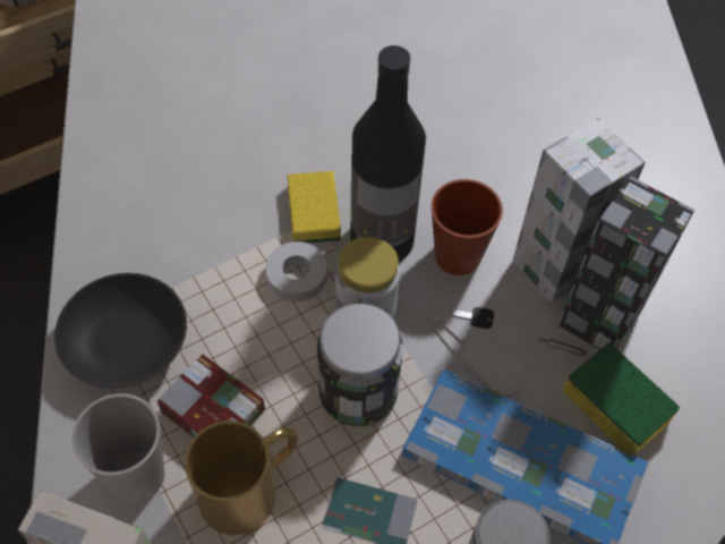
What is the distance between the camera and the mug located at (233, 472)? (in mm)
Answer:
Around 1014 mm
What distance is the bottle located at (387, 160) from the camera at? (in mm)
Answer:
Around 990 mm
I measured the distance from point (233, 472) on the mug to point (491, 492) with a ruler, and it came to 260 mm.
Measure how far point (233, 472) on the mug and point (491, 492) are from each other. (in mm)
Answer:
260 mm
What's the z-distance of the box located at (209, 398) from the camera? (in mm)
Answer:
Around 1026 mm
